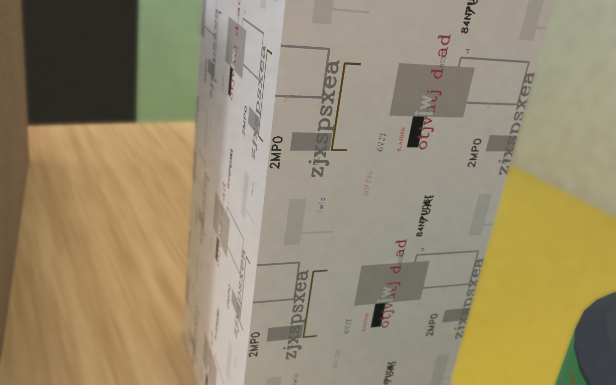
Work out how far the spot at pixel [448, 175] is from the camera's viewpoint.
16 cm or so.
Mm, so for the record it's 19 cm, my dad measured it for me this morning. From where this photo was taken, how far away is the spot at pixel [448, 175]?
I'll go with the given 19 cm.
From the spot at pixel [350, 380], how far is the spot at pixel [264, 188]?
8 cm
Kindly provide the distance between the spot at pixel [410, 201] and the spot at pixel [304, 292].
I get 4 cm.
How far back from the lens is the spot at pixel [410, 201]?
Depth: 19 cm.
